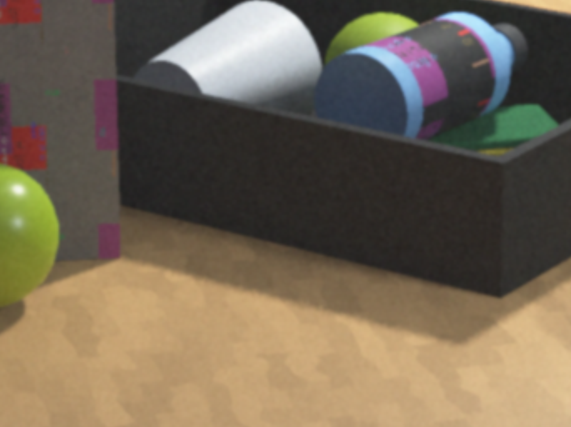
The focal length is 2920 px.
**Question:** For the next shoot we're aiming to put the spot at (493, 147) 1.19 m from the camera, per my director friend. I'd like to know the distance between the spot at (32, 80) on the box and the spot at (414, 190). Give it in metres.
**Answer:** About 0.21 m

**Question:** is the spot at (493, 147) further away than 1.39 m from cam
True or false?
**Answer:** True

